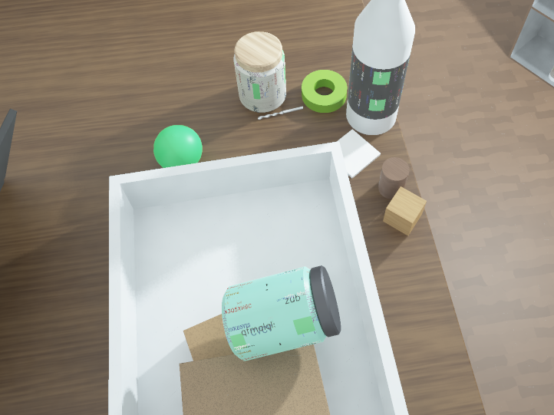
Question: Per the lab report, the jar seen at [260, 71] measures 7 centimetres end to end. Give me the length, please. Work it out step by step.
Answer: True size ≈ 7.0 cm (your figure)
So the length is 7.0 cm.
